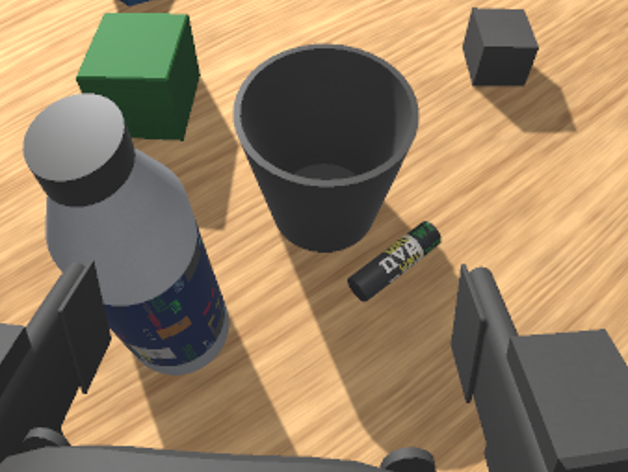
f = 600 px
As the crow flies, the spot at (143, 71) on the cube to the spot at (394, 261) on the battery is 15.7 cm.
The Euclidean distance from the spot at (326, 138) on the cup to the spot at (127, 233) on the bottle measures 15.6 cm.
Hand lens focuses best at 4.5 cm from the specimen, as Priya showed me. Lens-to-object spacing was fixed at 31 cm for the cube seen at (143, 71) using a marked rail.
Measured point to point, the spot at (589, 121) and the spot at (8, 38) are 43.3 cm apart.
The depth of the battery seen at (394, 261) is 30.1 cm.
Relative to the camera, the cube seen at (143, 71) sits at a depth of 31 cm.
